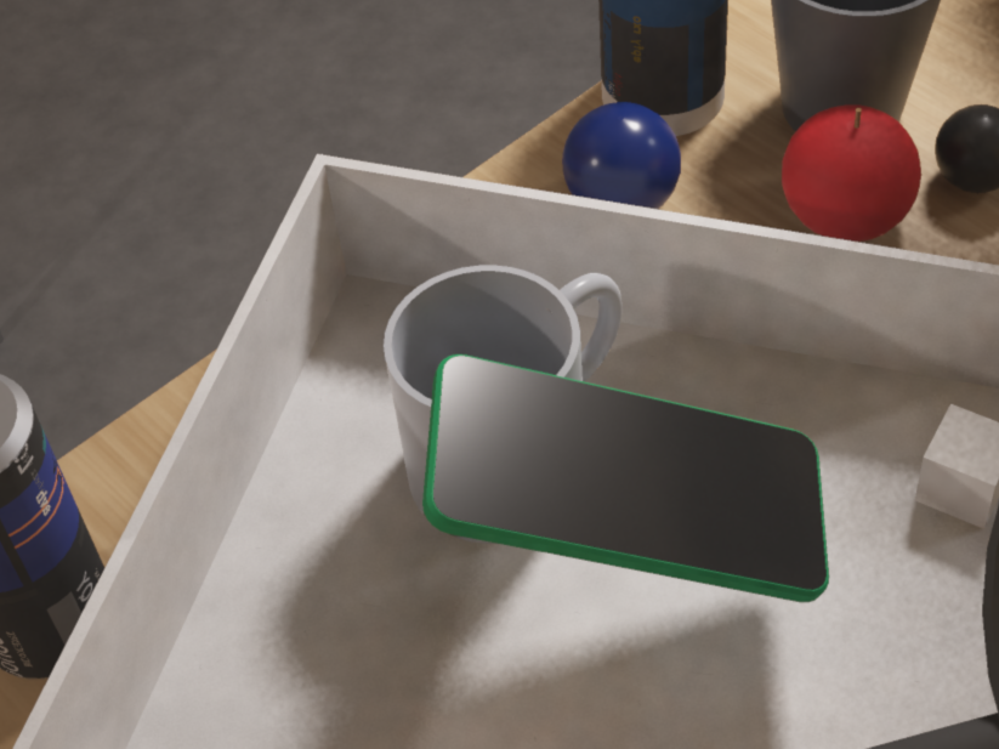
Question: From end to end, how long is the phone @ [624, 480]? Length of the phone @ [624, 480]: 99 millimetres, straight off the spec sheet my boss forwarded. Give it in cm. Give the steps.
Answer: Actual size ~ 9.9 cm (as stated)
There's nothing to calculate: the length is 9.9 cm.
